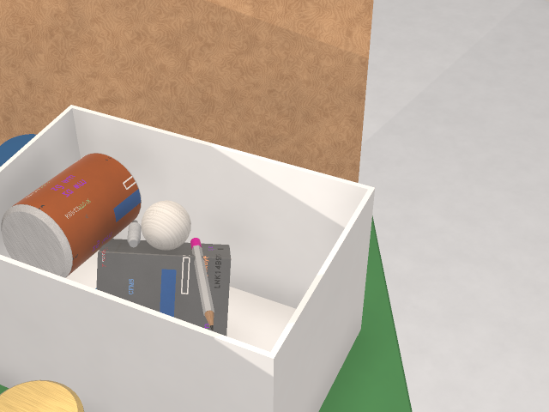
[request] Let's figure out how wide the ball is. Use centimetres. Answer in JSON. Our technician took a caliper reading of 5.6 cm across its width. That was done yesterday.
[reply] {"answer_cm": 5.6}
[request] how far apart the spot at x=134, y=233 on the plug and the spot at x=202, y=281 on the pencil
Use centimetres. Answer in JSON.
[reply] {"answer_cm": 12.1}
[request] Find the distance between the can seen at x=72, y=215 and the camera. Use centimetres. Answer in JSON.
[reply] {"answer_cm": 97.8}
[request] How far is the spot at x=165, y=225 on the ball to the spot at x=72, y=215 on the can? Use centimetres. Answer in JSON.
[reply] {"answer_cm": 10.5}
